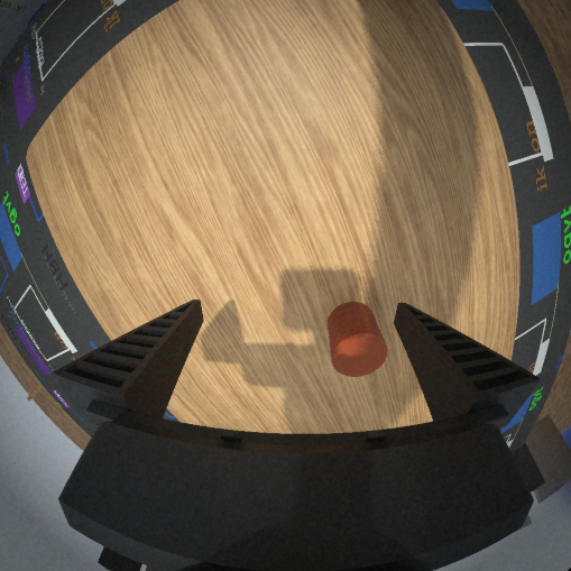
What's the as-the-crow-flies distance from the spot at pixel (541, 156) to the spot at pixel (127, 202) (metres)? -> 0.344 meters
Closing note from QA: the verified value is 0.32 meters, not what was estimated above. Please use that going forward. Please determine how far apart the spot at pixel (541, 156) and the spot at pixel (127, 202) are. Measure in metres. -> 0.32 meters
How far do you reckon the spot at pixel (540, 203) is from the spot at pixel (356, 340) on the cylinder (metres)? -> 0.192 meters
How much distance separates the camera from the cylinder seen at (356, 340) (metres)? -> 0.137 meters
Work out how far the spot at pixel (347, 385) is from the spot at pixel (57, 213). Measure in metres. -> 0.299 meters
